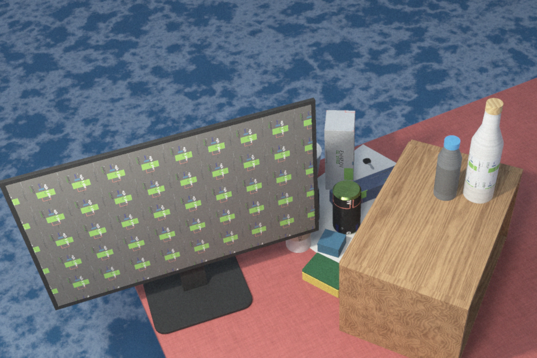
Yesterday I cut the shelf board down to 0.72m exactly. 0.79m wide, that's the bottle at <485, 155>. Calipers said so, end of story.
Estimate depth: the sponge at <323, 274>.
1.56m

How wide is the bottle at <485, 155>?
That 0.79m doesn't fit this picture. I'd estimate 0.06m.

